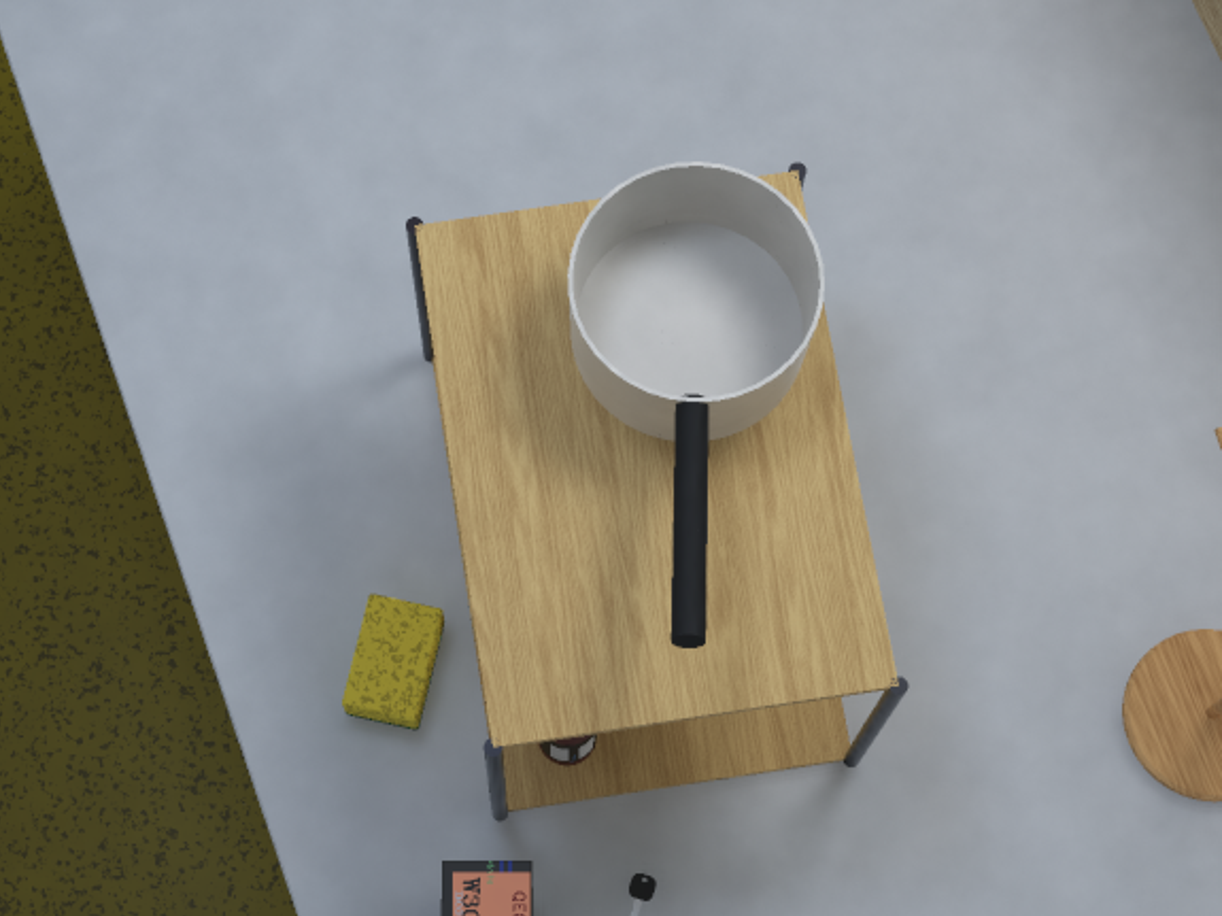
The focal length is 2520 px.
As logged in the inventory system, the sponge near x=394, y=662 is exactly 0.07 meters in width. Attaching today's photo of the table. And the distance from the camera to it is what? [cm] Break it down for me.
Real size = 7.0 cm (your figure)
Endpoints: (356, 652), (433, 671)
Size in pixels = √((433 − 356)² + (671 − 652)²) = 79 px
Distance = focal length × real size ÷ size in pixels = 2520 × 7.0 ÷ 79 = 223.3 cm
